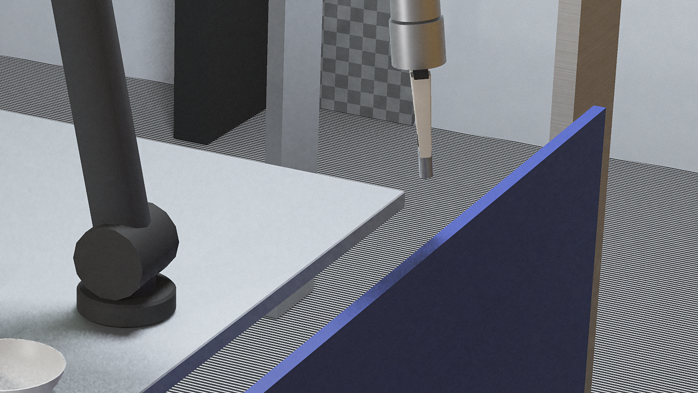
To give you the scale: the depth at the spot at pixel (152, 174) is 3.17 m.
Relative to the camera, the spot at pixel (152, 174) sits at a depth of 3.17 m.
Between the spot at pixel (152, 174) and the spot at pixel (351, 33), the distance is 1.94 m.
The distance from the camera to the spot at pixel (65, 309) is 2.76 m.
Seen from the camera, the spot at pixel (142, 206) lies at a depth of 2.71 m.
